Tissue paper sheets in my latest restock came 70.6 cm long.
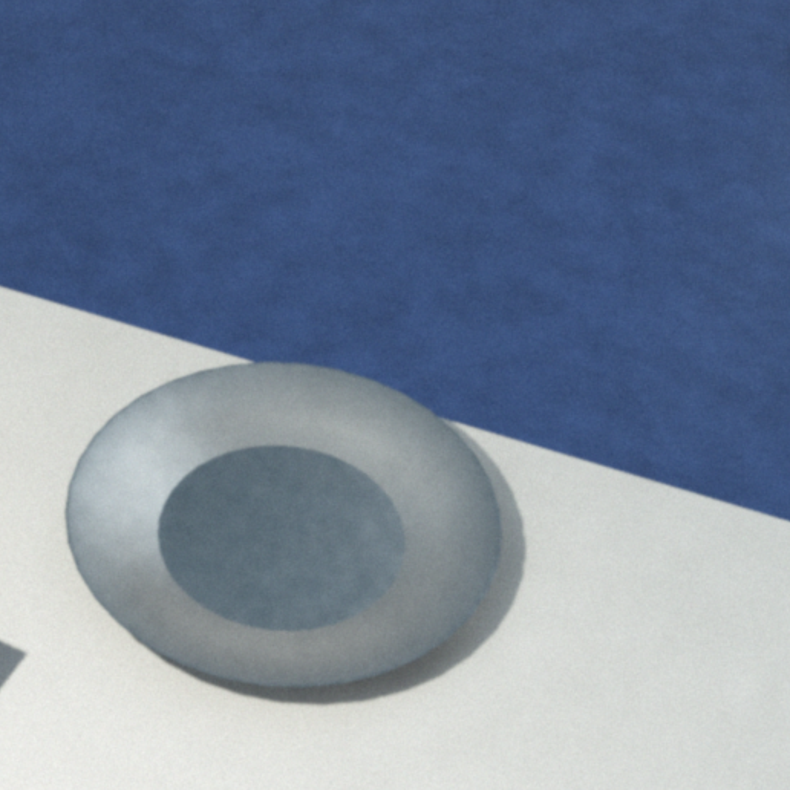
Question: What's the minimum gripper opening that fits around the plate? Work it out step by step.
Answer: Distance from the camera ≈ 98.5 cm
Endpoints: (64, 512), (500, 535)
Size in pixels = √((500 - 64)² + (535 - 512)²) = 437 px
Focal length ≈ 1720 px
Real size = distance from the camera · size in pixels / focal length = 98.5 · 437 / 1720 = 25.0 cm
